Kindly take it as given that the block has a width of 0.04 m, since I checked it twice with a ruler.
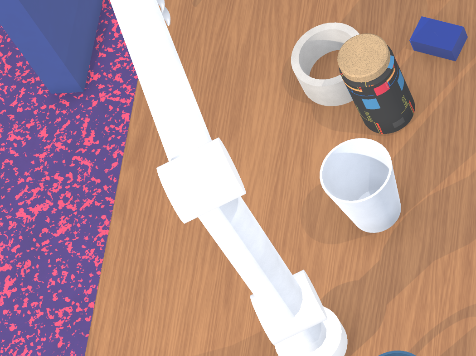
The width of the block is 0.04 m.
